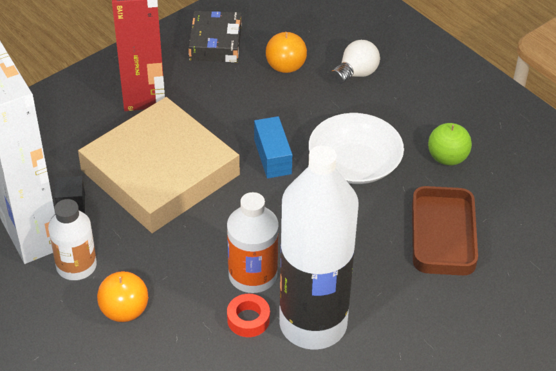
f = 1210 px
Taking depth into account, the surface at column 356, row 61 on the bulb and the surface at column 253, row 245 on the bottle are 1.4 ft apart.
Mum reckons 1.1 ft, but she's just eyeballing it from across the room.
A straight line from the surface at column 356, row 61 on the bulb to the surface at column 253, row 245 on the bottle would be 1.4 ft long.
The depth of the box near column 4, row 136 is 4.7 ft.
